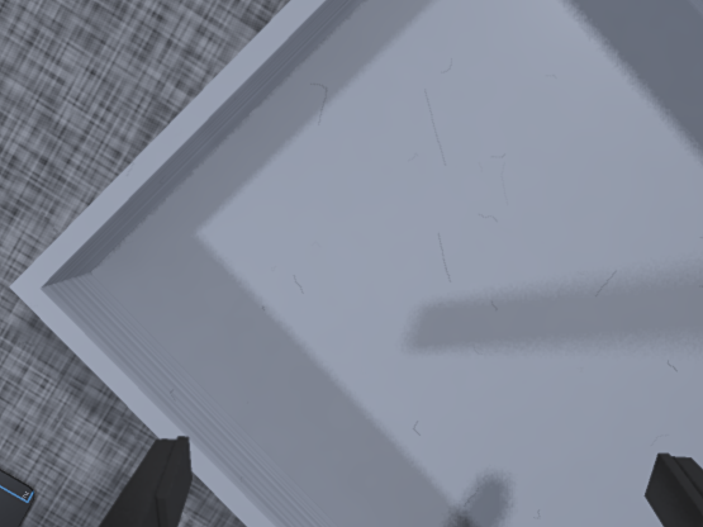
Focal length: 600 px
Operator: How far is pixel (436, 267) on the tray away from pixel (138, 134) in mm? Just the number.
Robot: 88
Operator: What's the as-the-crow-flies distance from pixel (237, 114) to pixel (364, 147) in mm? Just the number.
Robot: 33
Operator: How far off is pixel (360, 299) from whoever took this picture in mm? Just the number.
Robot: 162
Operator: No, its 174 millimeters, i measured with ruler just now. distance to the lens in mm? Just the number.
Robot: 174
